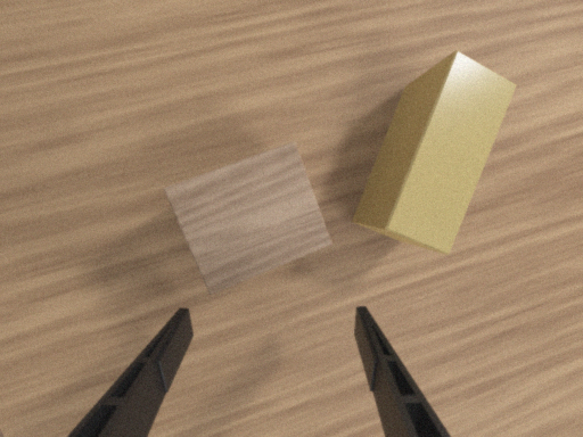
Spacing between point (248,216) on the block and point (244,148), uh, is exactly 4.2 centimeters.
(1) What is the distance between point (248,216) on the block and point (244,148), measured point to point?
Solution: 4.2 centimeters.
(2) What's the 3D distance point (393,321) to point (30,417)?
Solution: 14.2 centimeters.
